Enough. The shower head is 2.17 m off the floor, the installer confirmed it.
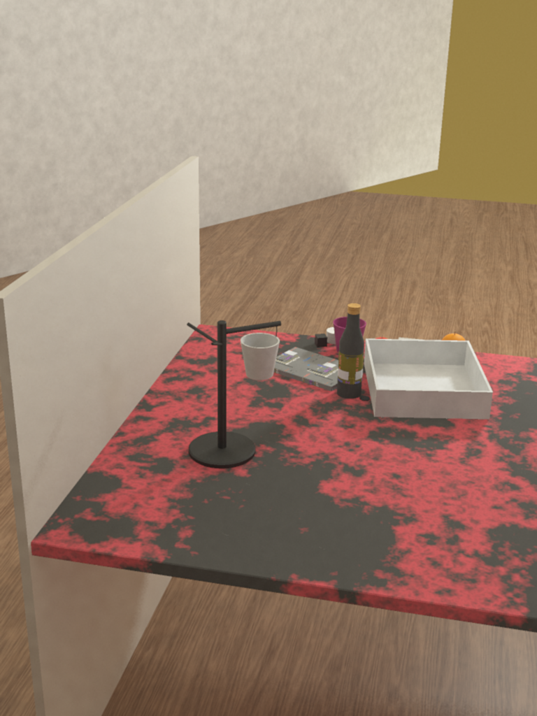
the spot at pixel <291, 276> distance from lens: 5.15 m
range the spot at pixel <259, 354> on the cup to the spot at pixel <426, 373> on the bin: 0.65 m
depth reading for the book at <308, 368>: 2.44 m
